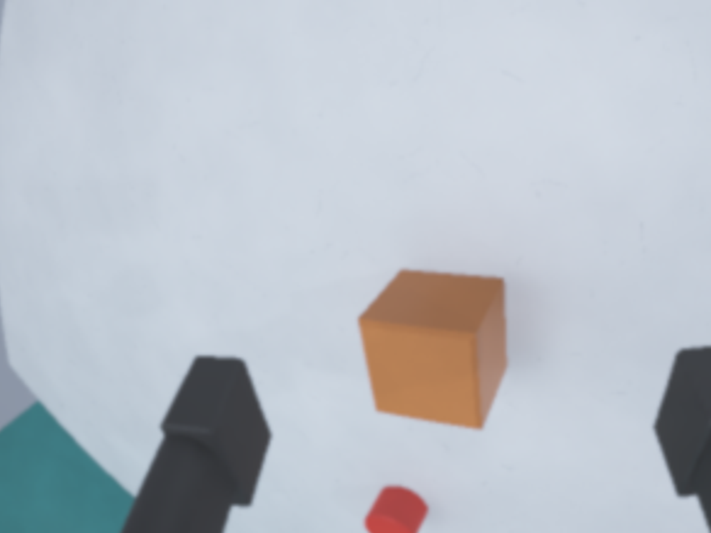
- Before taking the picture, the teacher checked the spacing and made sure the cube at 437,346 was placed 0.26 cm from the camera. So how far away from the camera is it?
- Roughly 14.6 cm. The 0.26 cm figure must have the wrong number or unit.
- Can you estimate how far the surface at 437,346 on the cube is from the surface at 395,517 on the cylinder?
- I get 12.1 cm.
